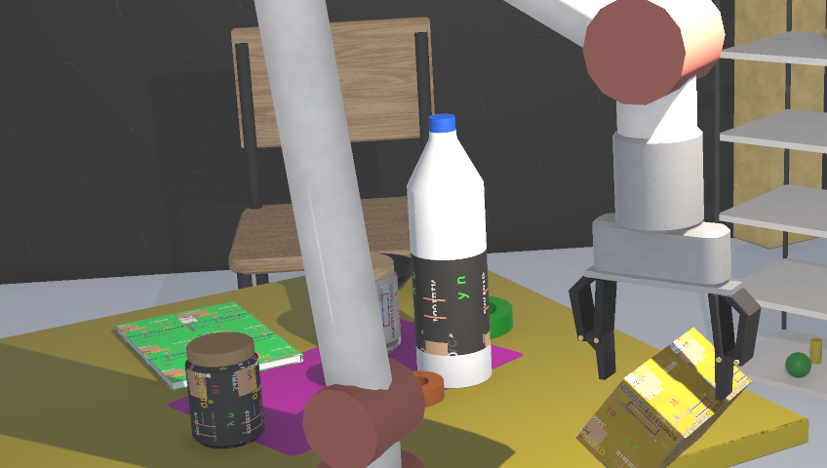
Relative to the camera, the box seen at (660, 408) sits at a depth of 114 cm.
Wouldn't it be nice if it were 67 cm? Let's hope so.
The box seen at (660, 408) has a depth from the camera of 114 cm.
